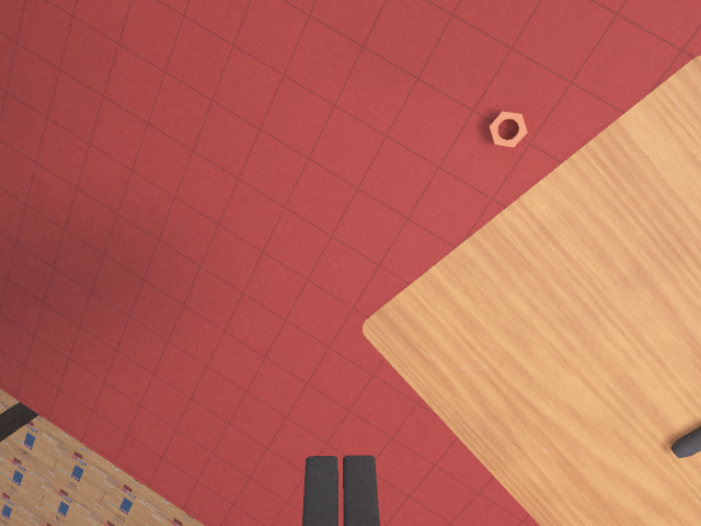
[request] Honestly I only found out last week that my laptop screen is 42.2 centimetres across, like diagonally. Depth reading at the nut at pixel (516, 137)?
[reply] The distance from the camera to the nut at pixel (516, 137) is 29.2 centimetres.
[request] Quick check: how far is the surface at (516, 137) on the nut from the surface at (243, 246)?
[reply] In the real scene, the surface at (516, 137) on the nut and the surface at (243, 246) are separated by 20.6 centimetres, point to point.
